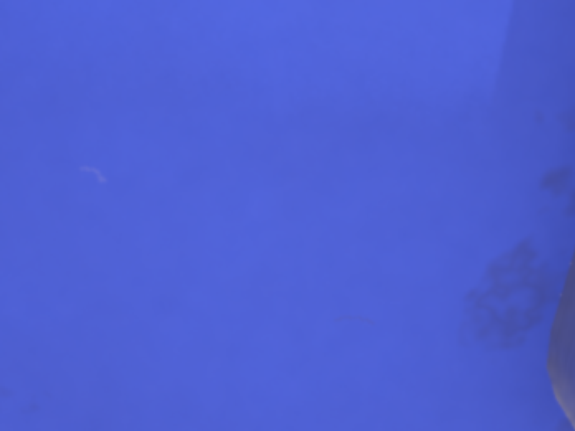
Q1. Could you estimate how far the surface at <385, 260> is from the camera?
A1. 13.9 cm

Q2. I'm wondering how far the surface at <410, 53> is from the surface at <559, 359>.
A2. 7.4 cm

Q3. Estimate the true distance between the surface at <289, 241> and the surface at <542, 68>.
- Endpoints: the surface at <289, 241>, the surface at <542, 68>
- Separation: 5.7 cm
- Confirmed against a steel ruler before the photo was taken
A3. 5.7 cm

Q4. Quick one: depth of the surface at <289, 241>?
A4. 13.3 cm

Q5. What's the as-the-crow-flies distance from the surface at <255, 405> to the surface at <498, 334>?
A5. 5.7 cm

